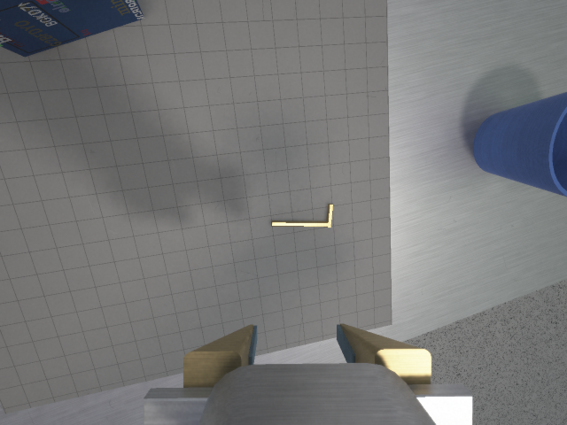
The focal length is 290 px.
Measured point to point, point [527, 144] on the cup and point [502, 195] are 0.097 meters apart.
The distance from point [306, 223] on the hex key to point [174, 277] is 0.125 meters.
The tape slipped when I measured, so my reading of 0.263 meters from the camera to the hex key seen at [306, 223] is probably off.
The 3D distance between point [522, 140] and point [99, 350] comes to 0.392 meters.
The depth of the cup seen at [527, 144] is 0.225 meters.
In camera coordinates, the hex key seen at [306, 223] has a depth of 0.264 meters.
